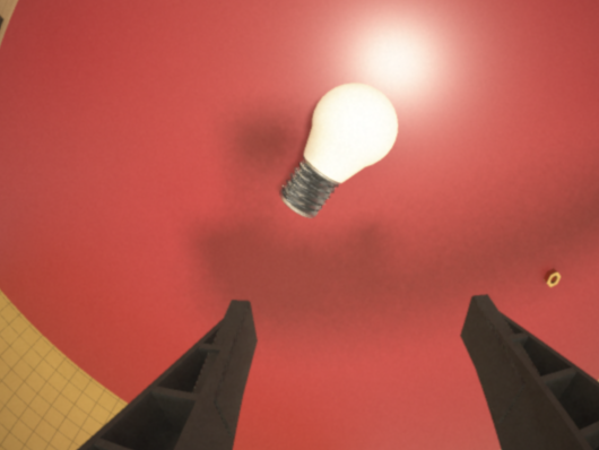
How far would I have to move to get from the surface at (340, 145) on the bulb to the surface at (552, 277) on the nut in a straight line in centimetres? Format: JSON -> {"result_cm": 21.8}
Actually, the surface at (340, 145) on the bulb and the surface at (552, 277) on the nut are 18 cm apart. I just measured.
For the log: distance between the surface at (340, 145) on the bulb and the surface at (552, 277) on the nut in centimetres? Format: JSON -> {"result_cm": 18}
